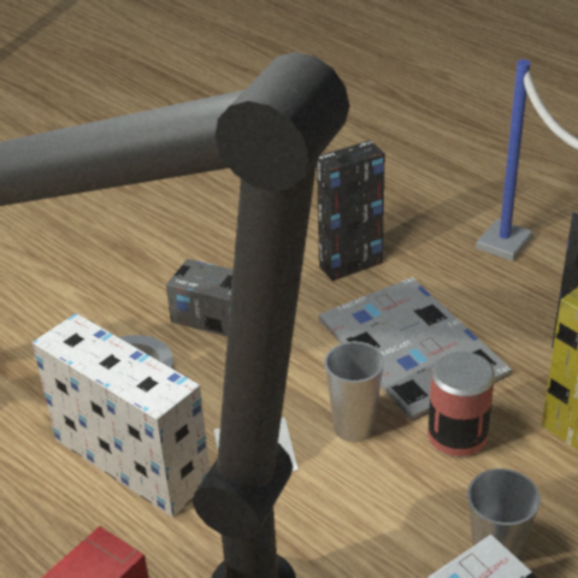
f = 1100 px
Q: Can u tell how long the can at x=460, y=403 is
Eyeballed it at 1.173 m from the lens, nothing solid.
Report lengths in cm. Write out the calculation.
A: Depth ≈ 129.9 cm
Opposite edges: (457, 456), (464, 351)
Apparent span = √((464 - 457)² + (456 - 351)²) = 105 px
Physical span = depth · apparent span / focal length = 129.9 · 105 / 1100 = 12.4 cm
